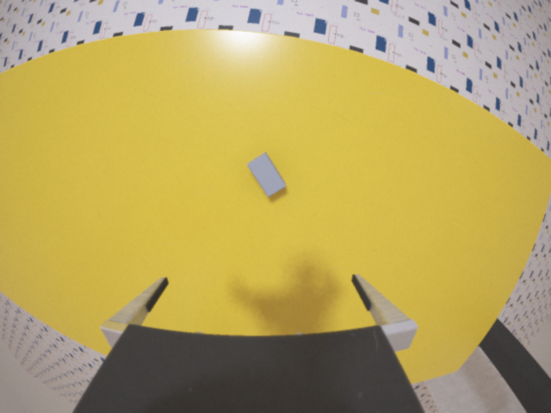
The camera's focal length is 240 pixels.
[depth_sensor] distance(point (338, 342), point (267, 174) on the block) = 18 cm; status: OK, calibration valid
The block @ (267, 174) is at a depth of 23 cm.
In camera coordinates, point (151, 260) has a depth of 28 cm.
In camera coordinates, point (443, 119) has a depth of 23 cm.
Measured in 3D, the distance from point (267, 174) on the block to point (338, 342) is 18 cm.
